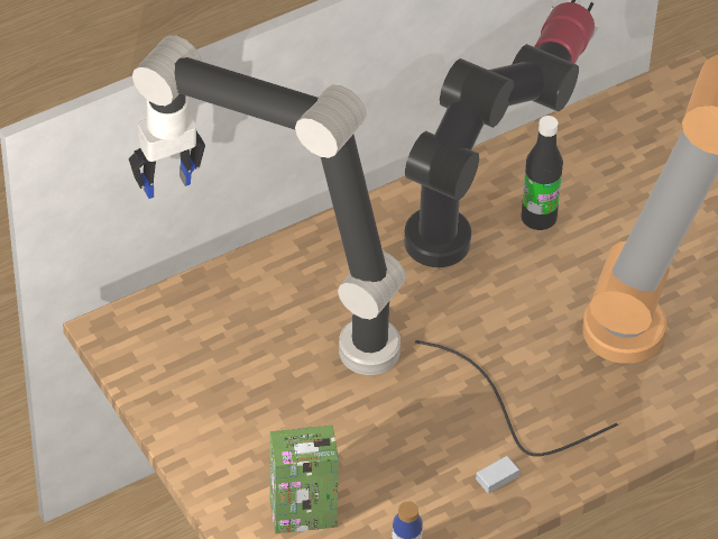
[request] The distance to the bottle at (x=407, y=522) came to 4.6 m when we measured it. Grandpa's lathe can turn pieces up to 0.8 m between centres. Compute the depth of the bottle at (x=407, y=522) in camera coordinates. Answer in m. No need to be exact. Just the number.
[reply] 4.6
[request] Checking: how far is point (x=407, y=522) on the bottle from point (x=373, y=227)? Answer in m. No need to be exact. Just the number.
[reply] 0.5
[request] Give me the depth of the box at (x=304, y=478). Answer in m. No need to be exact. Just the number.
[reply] 4.6
